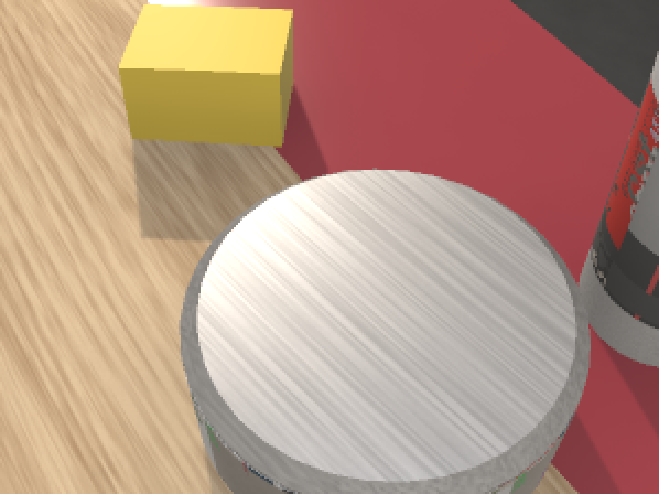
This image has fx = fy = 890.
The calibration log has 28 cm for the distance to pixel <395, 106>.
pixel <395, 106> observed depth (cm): 28
